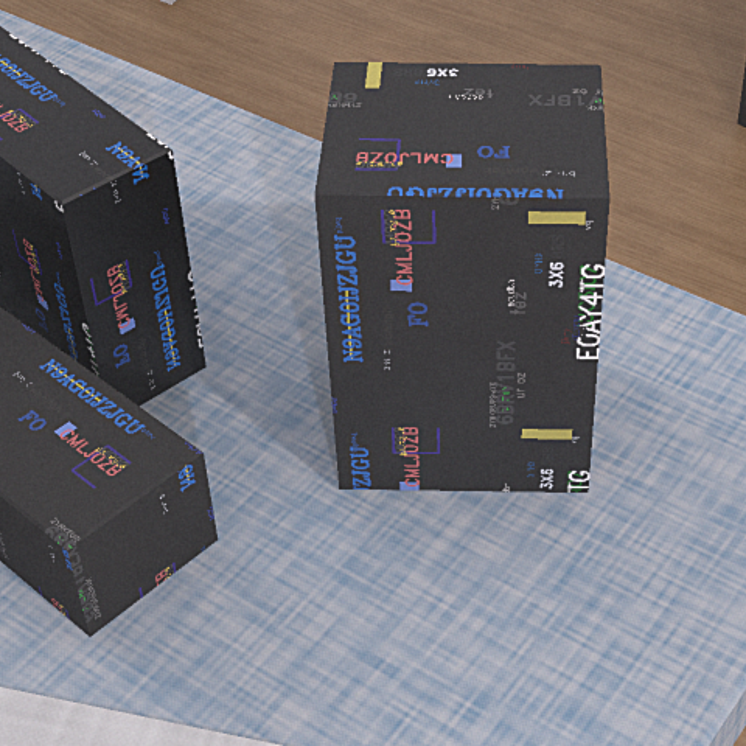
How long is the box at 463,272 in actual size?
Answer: 0.126 m
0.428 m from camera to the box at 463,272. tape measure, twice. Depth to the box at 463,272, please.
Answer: 0.428 m
